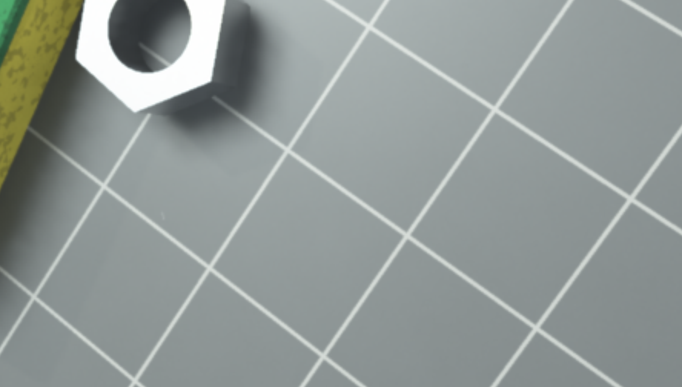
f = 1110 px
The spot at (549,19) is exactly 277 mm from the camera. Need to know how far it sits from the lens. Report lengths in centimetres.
27.7 centimetres

